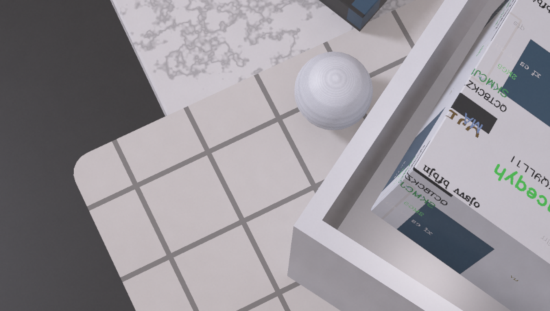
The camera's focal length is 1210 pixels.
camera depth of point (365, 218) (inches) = 34.5
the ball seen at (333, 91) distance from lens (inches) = 33.3
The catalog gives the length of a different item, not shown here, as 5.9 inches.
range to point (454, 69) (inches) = 35.8
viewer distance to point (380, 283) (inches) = 27.5
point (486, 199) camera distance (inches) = 25.9
